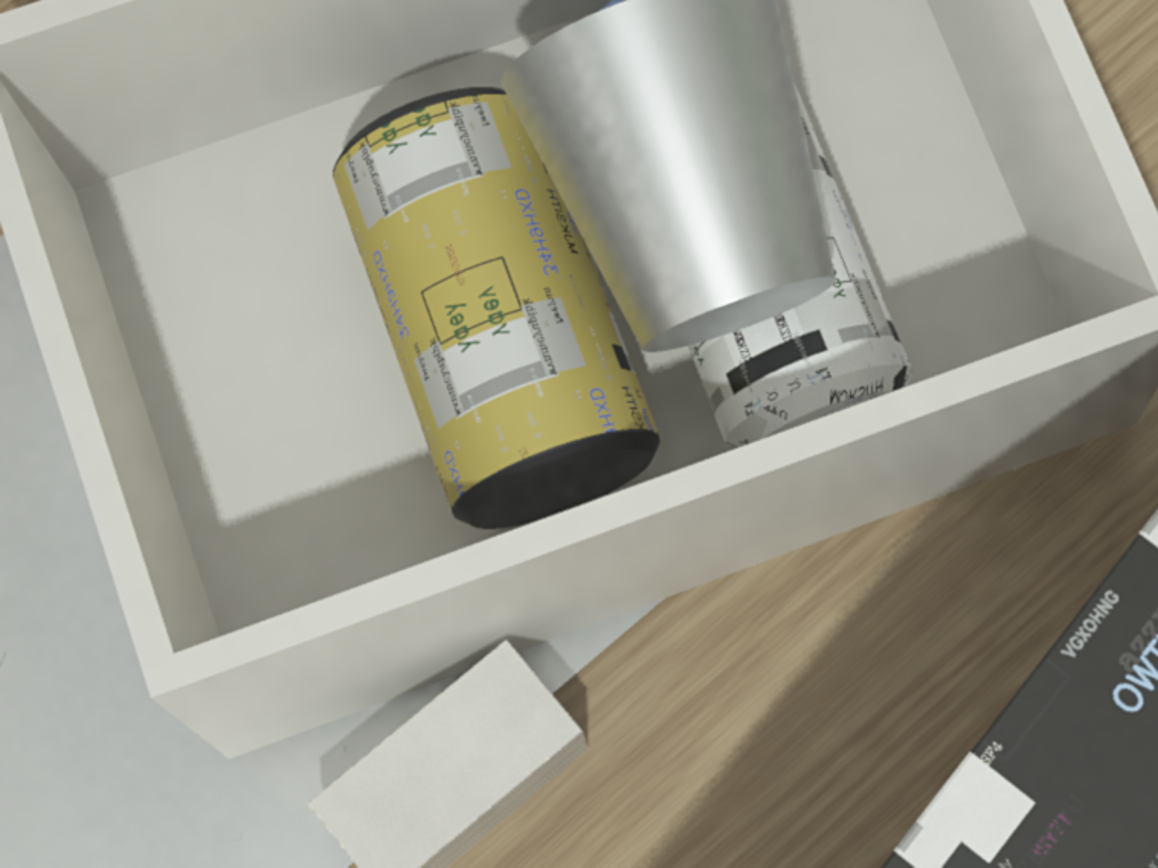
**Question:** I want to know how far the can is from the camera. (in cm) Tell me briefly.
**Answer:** The can sits about 79.4 cm away.

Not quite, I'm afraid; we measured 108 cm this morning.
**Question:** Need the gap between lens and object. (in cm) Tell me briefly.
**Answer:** It's 108 cm, as stated.

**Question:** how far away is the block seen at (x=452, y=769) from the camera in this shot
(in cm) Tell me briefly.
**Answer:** Depth: 106.8 cm.

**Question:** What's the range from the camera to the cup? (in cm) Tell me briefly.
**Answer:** Depth: 100.9 cm.

